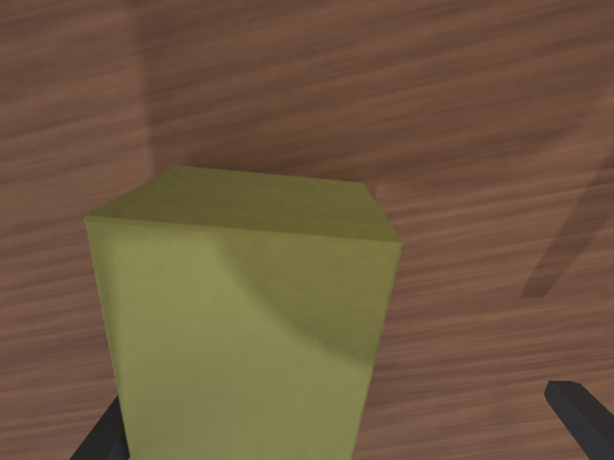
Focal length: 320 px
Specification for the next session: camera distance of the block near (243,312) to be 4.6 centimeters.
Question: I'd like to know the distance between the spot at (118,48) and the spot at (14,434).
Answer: approximately 15.1 centimeters

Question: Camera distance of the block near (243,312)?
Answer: approximately 5.4 centimeters

